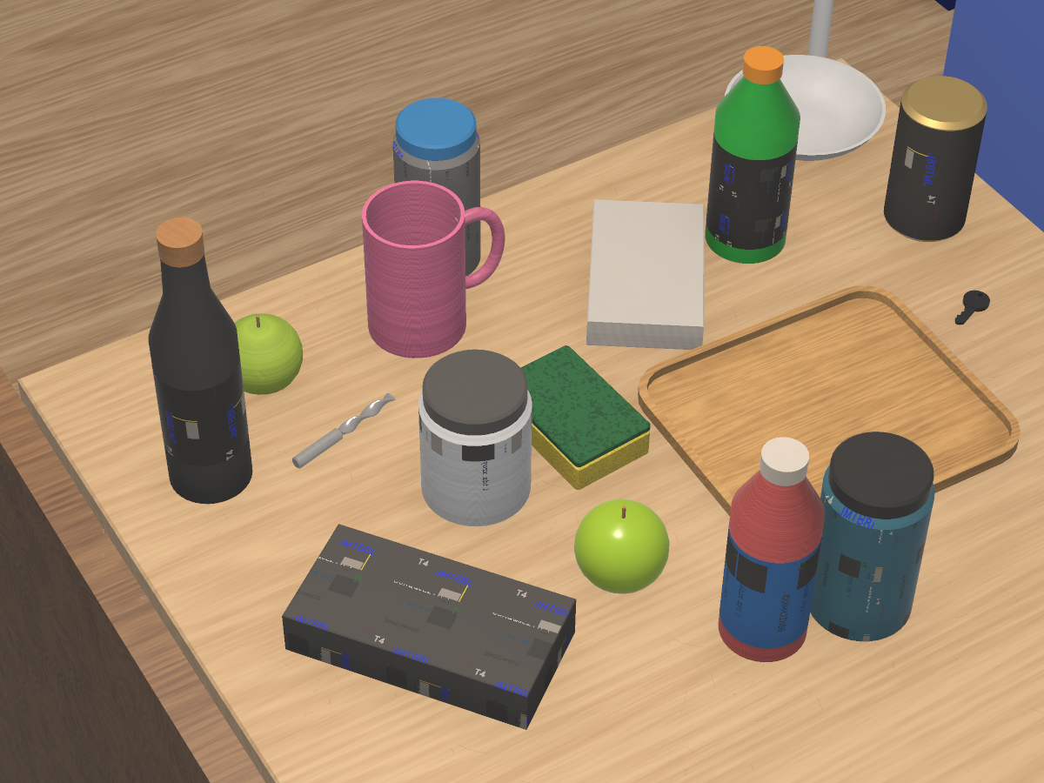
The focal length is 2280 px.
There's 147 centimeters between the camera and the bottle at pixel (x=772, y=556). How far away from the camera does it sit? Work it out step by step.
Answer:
Distance: about 147.0 cm (given)
No estimate is needed, so the answer is 147.0 cm.
